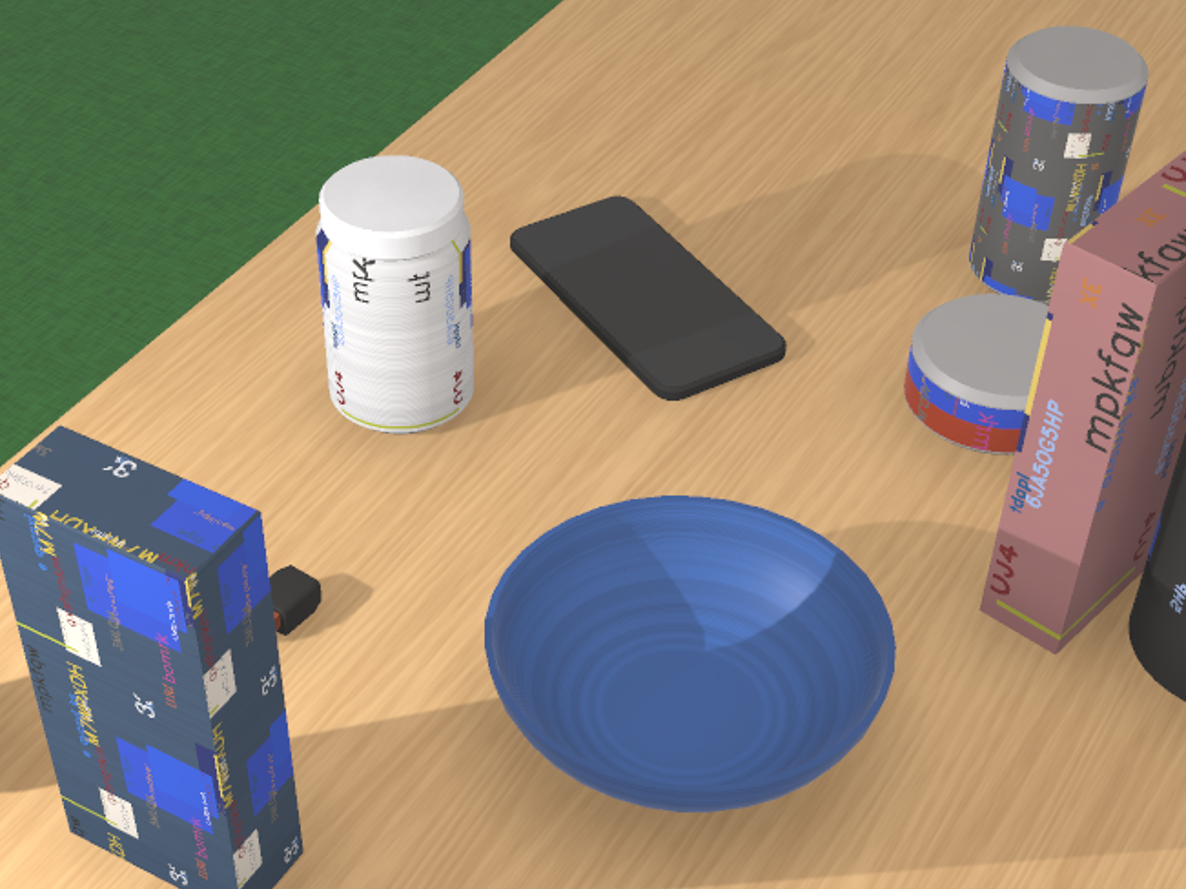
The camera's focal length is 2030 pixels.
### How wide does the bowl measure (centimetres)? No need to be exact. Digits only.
16

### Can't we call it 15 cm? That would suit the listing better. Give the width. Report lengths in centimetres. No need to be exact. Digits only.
16

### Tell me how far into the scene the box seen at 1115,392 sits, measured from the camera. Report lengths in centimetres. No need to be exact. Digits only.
75

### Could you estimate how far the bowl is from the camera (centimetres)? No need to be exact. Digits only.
84

